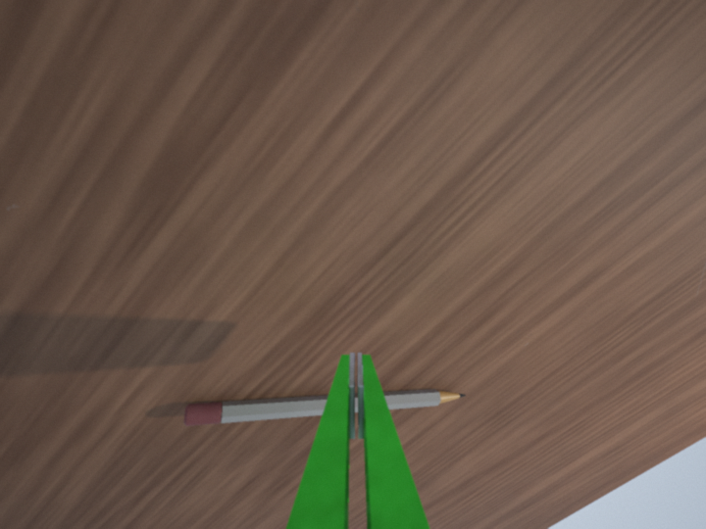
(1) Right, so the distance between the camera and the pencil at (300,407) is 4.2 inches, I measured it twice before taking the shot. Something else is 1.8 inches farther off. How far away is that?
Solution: 6 inches
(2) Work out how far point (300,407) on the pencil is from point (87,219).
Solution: Approx. 3 inches
